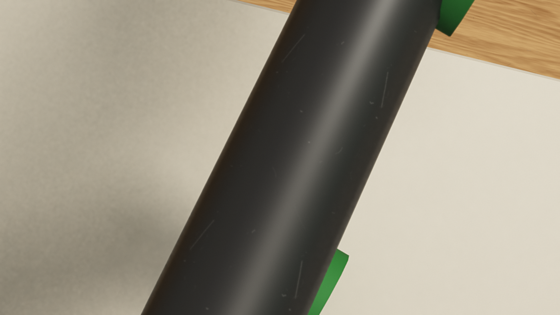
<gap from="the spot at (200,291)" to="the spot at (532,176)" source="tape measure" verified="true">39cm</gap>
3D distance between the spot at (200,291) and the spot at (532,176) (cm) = 39
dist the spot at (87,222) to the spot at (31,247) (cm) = 3.1
